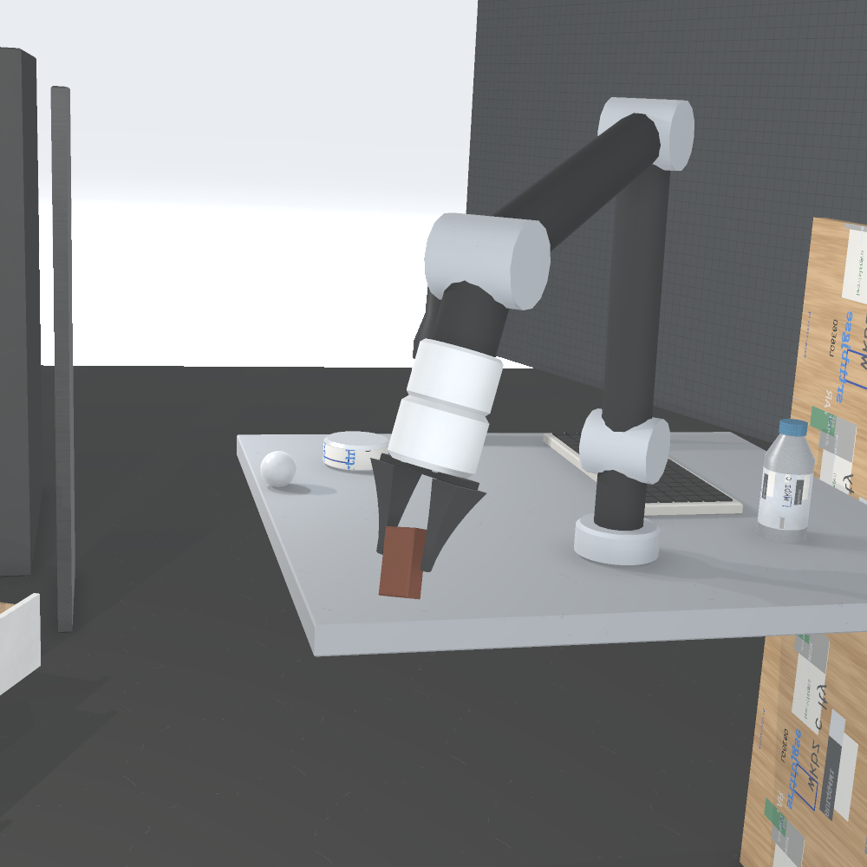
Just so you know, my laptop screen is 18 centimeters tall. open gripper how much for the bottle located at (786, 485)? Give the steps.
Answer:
Depth ~ 149.8 cm
Endpoints: (762, 478), (812, 483)
Size in pixels = sqrt((812 - 762)**2 + (483 - 478)**2) = 50 px
Focal length ~ 1360 px
Actual size = depth * size in pixels / focal length = 149.8 * 50 / 1360 = 5.5 cm
